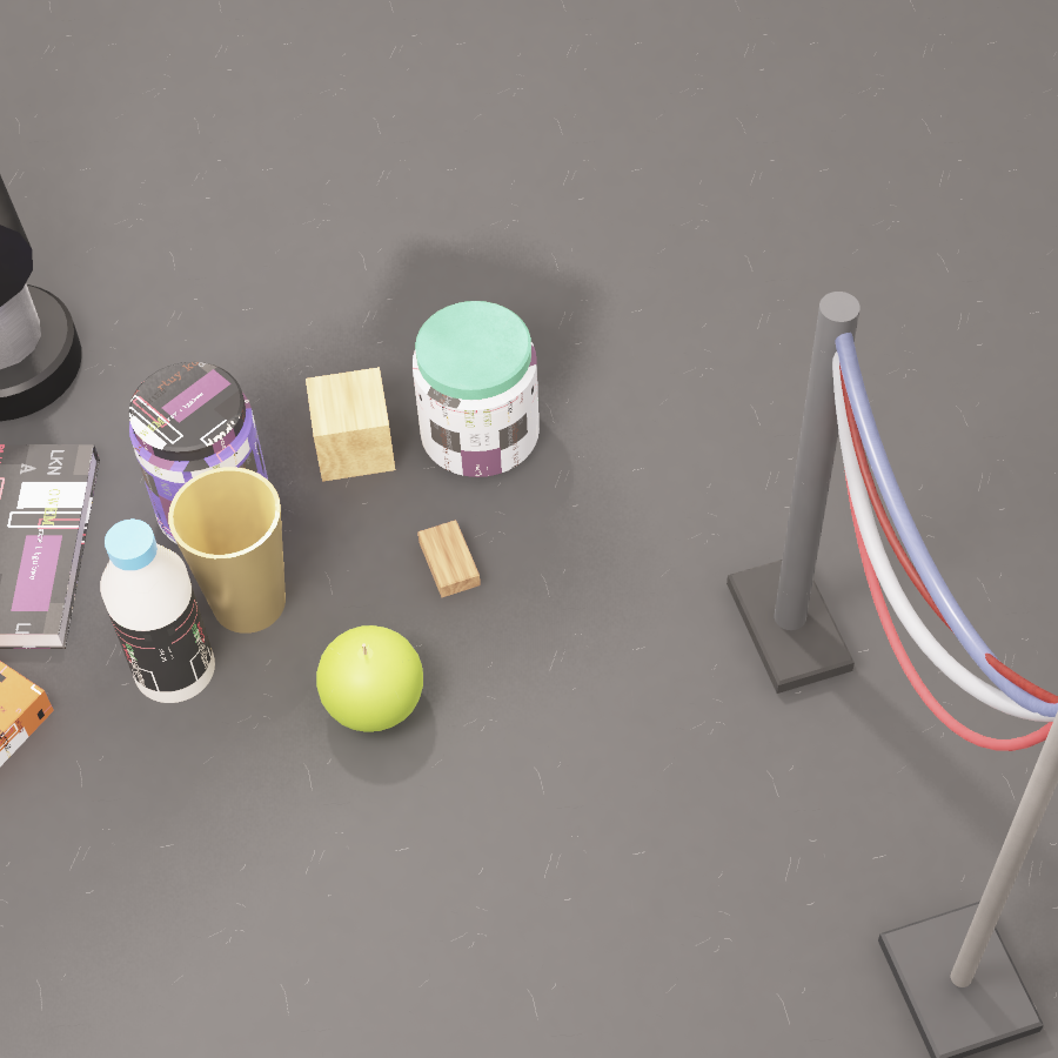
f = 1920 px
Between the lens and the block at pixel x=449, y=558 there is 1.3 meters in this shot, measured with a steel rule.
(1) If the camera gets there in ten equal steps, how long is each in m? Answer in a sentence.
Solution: That would be 0.13 meters.
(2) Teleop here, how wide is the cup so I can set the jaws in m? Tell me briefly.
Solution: 0.07 meters
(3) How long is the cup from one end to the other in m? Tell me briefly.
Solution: 0.11 meters.
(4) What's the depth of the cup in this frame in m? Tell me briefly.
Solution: 1.27 meters from the camera.
